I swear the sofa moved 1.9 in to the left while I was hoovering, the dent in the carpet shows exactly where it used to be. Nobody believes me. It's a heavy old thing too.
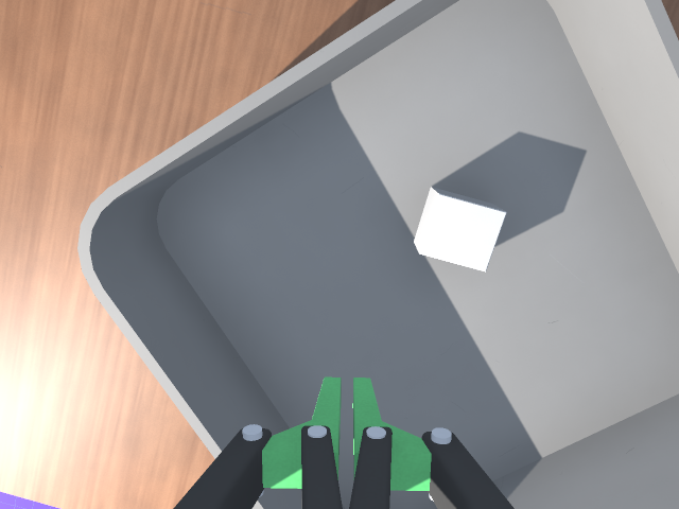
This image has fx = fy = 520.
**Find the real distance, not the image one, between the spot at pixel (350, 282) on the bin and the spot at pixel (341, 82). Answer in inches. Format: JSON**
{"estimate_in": 4.4}

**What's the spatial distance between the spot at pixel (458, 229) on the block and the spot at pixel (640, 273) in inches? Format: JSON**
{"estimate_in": 4.6}

